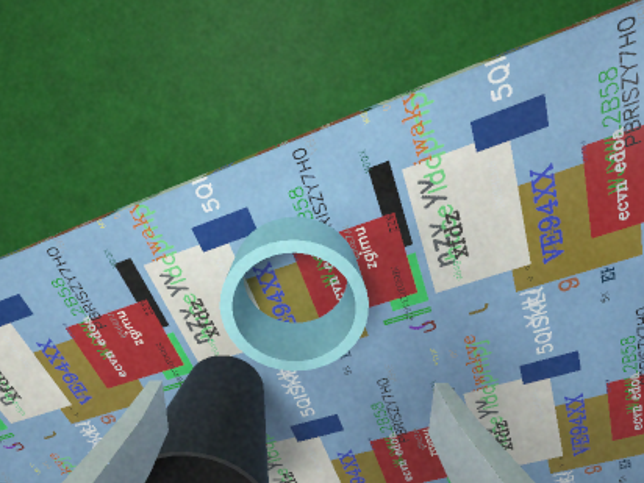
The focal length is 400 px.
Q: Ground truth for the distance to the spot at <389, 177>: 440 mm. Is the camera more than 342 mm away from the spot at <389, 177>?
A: Yep
